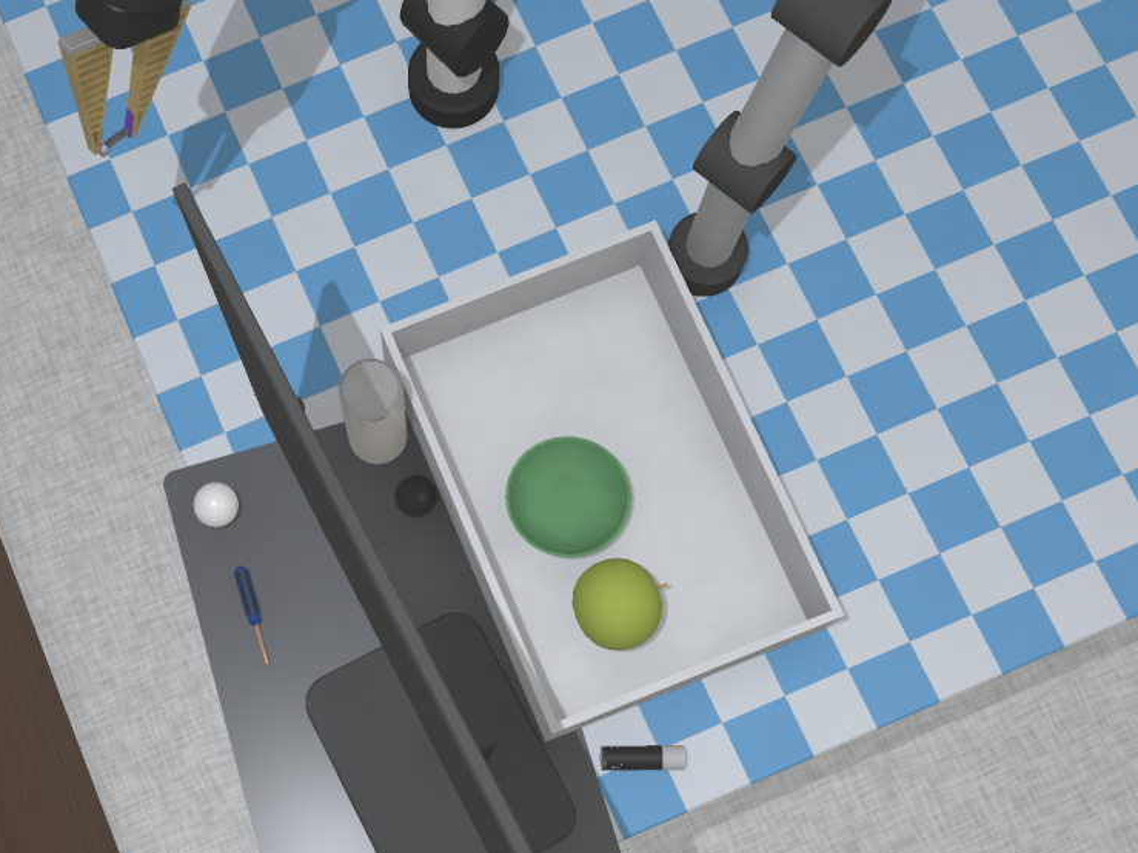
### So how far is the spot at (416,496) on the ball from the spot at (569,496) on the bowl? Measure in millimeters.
140 mm

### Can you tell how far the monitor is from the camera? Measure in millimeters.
1194 mm

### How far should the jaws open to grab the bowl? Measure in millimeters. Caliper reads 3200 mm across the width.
That 3200 mm doesn't fit this picture. I'd estimate 110 mm.

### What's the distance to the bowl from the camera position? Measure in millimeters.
1236 mm

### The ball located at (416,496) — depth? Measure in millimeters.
1209 mm

